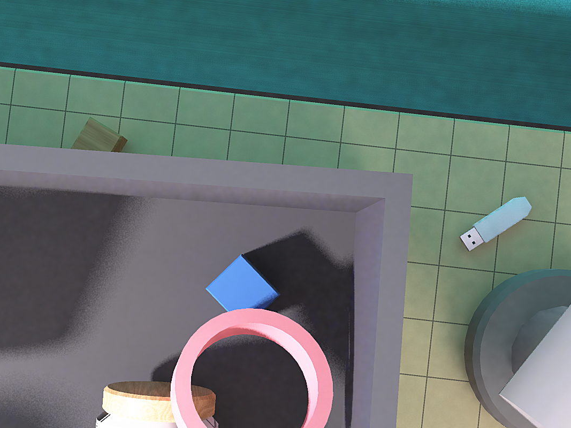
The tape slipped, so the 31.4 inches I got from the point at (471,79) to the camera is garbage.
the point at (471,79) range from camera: 42.7 inches
